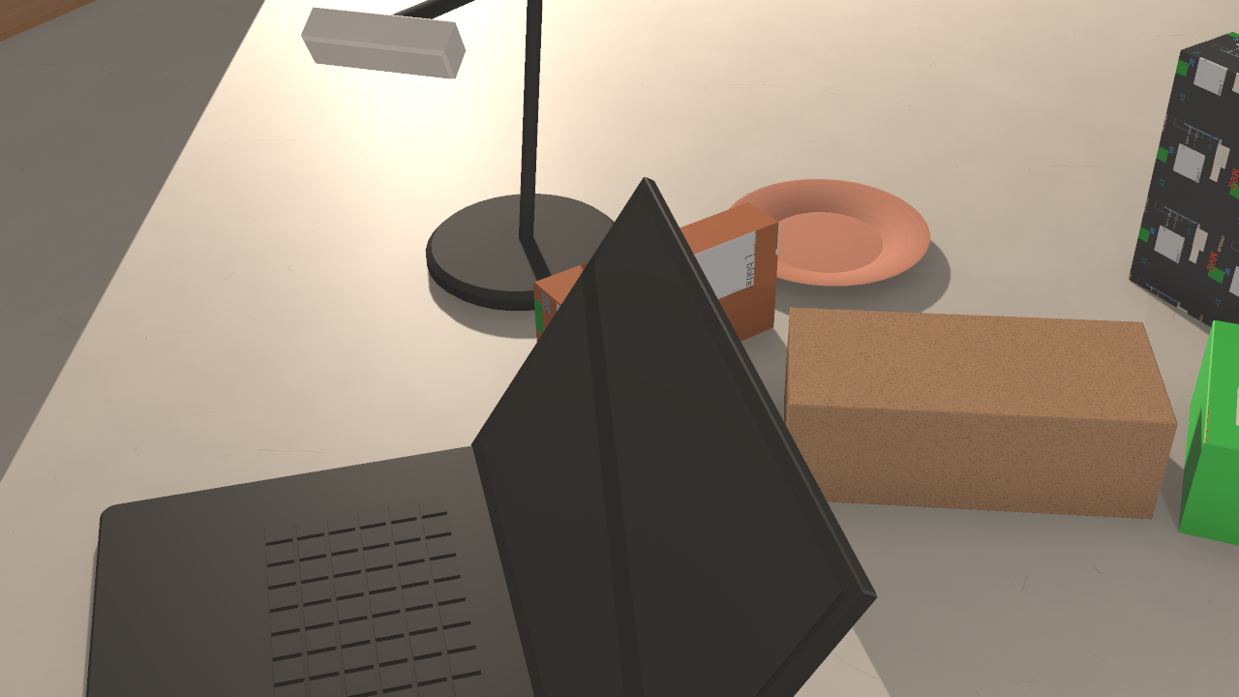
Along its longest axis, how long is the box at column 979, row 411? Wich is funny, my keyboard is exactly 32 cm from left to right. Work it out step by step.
Distance from the camera ≈ 86.0 cm
Edge pixels: (784, 401), (1176, 422)
Size in pixels = sqrt((1176 - 784)^2 + (422 - 401)^2) = 393 px
Focal length ≈ 1430 px
Actual size = distance from the camera * size in pixels / focal length = 86.0 * 393 / 1430 = 23.6 cm
